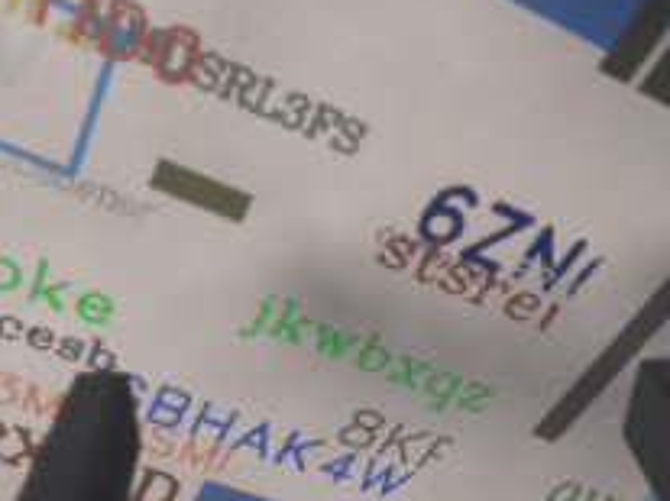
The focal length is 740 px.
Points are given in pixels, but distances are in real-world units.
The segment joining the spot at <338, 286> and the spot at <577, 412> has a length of 6 centimeters.
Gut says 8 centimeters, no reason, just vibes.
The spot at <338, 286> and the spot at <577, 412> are 6 centimeters apart.
